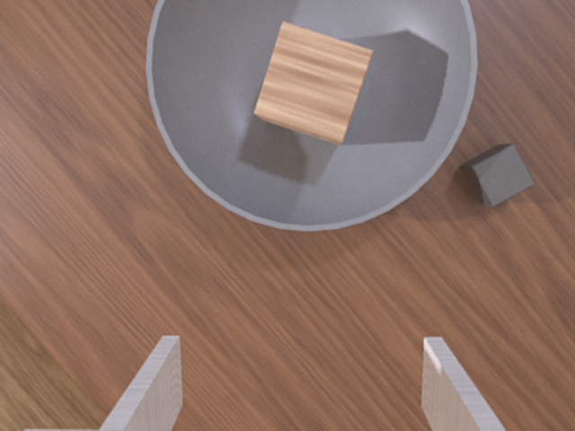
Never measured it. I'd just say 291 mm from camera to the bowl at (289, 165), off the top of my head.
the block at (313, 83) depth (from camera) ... 248 mm
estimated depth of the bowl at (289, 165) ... 296 mm
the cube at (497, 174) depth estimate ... 272 mm
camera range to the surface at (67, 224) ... 317 mm
